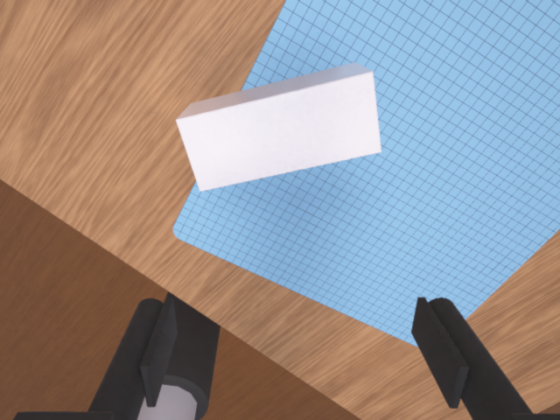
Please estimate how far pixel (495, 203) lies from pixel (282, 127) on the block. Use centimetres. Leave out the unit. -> 21.5
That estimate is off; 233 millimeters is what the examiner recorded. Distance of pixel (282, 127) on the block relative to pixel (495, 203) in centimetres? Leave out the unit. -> 23.3
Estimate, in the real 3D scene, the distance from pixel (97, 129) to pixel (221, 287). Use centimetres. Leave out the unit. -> 20.2
